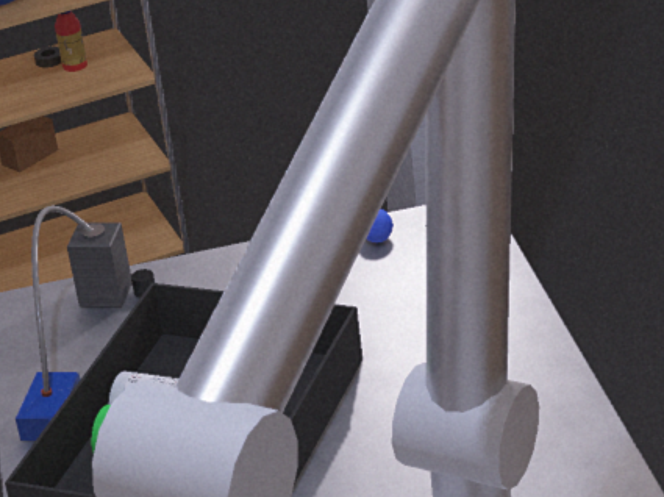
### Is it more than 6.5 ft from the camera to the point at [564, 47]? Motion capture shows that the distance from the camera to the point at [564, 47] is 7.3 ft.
Yep

